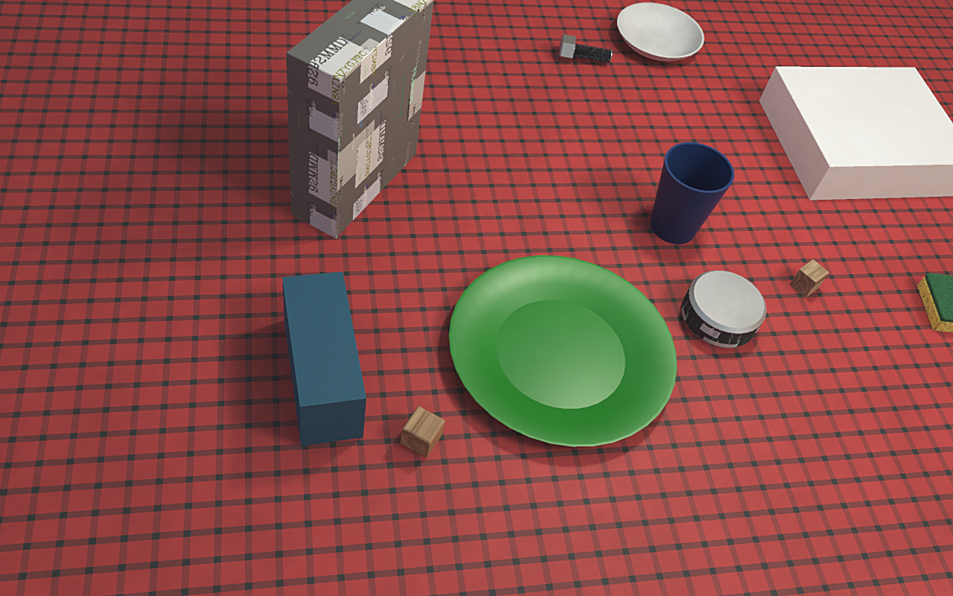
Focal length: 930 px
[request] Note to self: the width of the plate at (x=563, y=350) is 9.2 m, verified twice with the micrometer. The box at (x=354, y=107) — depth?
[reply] 35.4in.
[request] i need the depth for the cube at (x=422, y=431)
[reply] 33.4in.
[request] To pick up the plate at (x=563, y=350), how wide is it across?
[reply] I think there's been a mix-up: it looks like 9.2in, not 9.2 m.
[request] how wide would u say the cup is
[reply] 2.7in.
